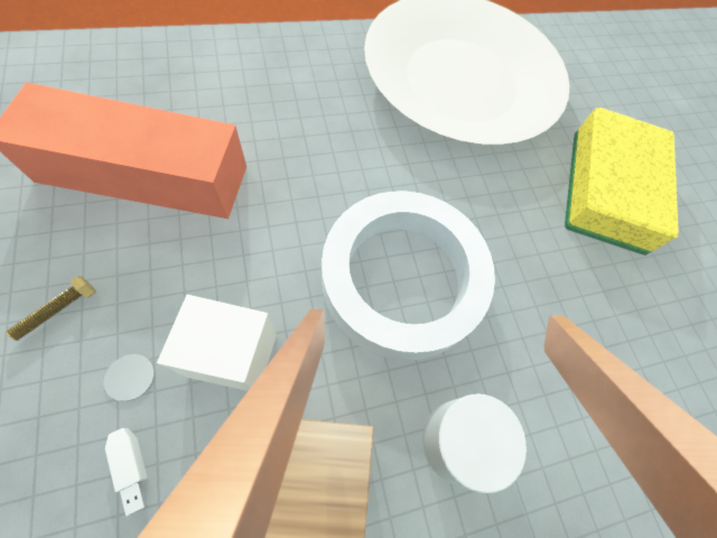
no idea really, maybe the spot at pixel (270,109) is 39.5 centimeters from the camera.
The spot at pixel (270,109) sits 31.1 centimeters from the camera.
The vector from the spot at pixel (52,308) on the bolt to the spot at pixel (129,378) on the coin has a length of 5.9 centimeters.
